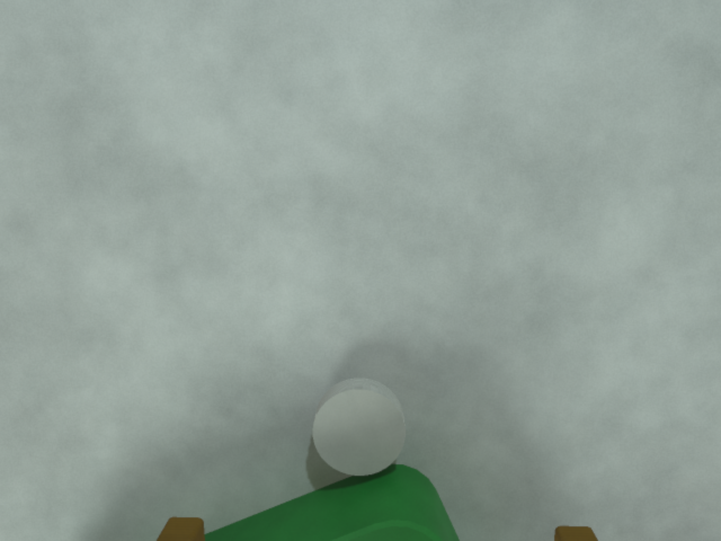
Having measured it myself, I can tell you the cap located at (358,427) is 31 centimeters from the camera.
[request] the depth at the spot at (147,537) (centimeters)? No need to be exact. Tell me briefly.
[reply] Depth: 34 centimeters.
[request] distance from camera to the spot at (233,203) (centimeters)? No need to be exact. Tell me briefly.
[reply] Depth: 31 centimeters.
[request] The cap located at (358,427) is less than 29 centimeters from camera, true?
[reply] no
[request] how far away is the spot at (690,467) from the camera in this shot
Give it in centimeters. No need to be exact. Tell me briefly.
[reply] 33 centimeters from the camera.
